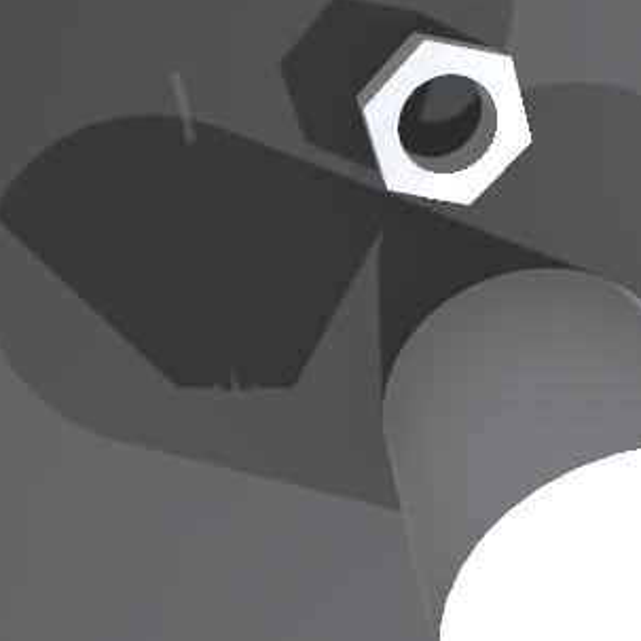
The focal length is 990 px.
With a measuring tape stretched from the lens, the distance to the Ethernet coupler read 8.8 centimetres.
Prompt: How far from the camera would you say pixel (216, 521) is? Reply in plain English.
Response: Measured from the camera, pixel (216, 521) is 16.1 centimetres away.

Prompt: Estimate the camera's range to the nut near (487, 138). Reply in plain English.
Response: The distance from the camera to the nut near (487, 138) is 13.3 centimetres.

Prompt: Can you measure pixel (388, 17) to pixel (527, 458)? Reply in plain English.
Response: The 3D distance between pixel (388, 17) and pixel (527, 458) comes to 6.3 centimetres.

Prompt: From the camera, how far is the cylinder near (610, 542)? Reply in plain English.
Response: Measured from the camera, the cylinder near (610, 542) is 10.2 centimetres away.

